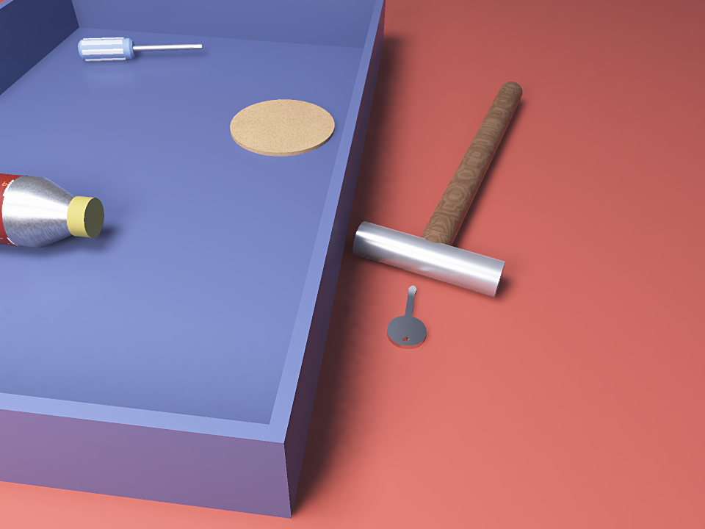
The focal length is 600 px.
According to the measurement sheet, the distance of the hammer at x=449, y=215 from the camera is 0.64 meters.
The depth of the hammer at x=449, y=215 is 0.64 meters.
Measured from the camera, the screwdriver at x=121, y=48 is 0.94 meters away.
